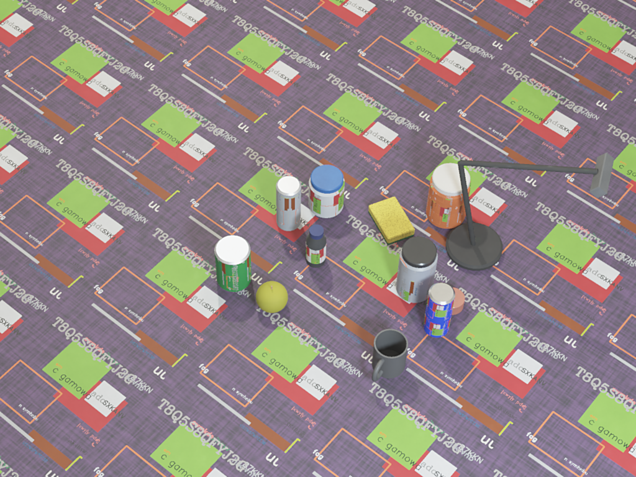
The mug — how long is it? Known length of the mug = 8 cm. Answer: 8 cm
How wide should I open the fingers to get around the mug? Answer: 5 cm
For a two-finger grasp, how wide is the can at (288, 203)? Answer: 4 cm
